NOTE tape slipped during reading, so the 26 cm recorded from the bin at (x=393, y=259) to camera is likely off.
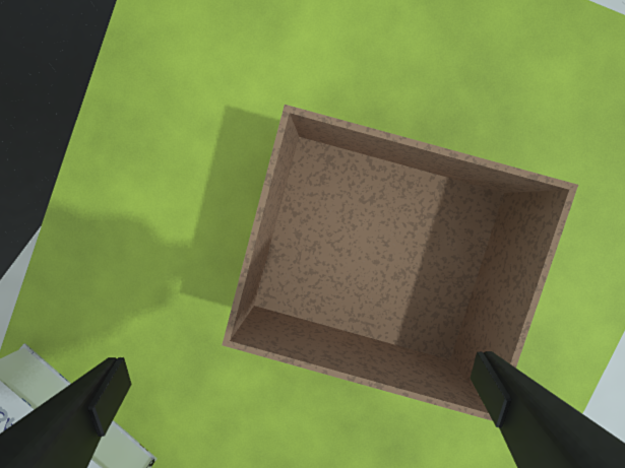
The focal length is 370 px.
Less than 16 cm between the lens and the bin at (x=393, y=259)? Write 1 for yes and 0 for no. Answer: 0
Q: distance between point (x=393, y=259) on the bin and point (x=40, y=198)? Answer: around 111.1 cm
